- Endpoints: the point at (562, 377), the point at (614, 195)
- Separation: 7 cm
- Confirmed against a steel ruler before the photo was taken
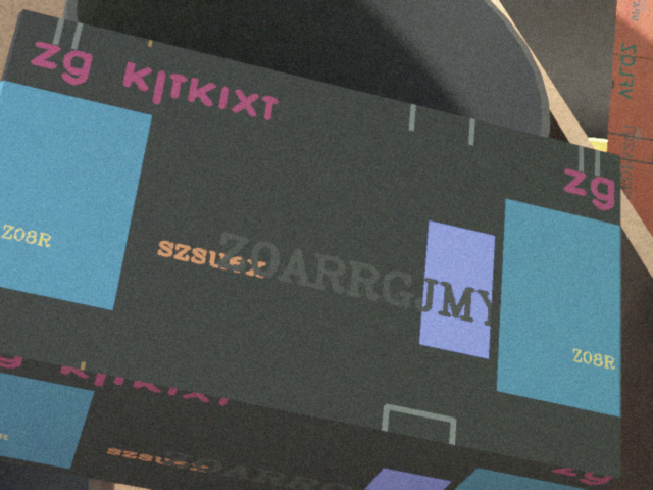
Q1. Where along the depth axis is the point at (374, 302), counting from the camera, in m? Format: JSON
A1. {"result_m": 0.414}

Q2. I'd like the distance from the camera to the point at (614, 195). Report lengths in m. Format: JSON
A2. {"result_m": 0.455}

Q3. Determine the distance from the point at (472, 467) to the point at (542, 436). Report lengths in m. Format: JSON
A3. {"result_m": 0.022}

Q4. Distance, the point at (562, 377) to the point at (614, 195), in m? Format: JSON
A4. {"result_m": 0.07}

